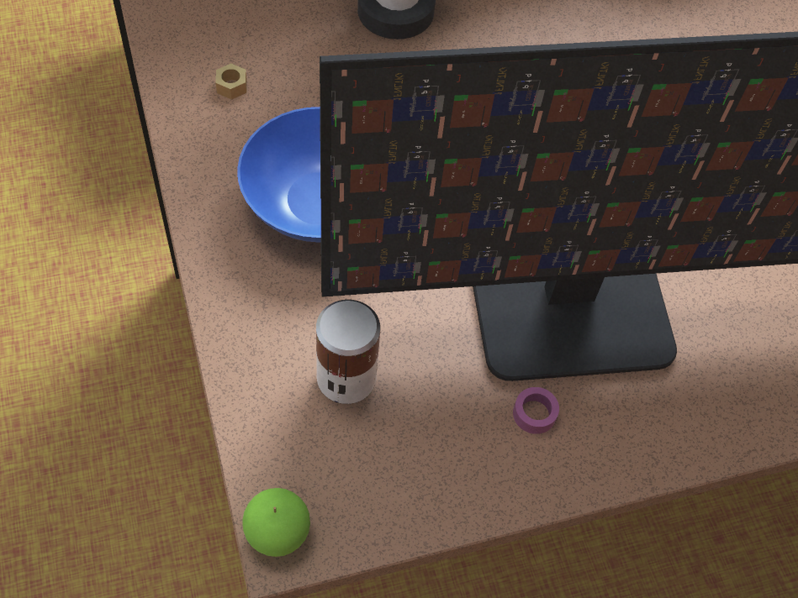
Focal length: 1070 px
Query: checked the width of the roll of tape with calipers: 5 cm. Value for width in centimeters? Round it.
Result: 5 cm
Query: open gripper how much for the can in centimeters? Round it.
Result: 7 cm
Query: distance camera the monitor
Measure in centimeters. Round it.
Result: 109 cm
